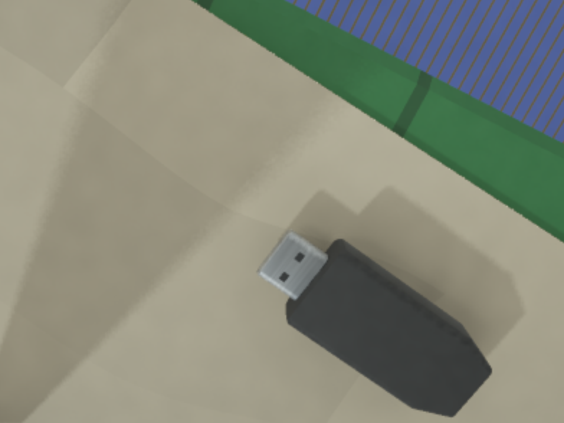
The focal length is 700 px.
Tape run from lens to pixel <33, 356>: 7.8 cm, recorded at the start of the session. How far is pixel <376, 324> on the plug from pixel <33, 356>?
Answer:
3.7 cm
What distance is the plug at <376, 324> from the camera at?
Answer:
7.2 cm.
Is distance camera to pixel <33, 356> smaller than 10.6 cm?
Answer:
yes
